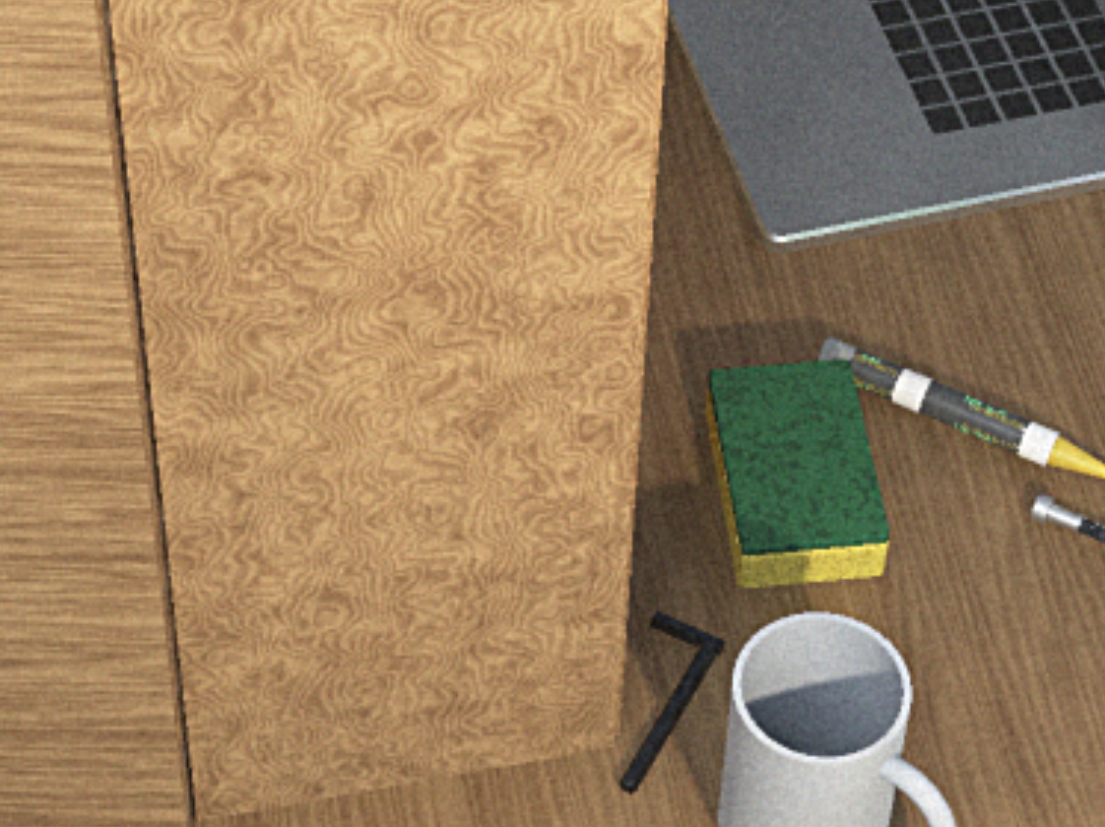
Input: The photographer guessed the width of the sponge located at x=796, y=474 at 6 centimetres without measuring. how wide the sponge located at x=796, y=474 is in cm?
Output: 7
